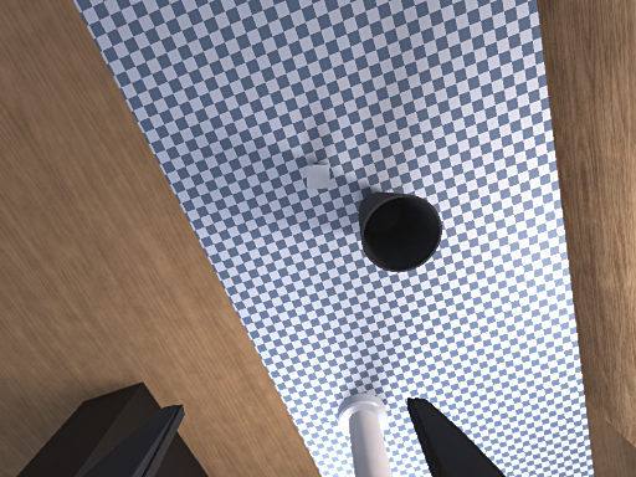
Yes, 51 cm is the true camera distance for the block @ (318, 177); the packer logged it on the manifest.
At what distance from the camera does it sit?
51 cm
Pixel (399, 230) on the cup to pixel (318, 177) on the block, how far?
18.1 cm
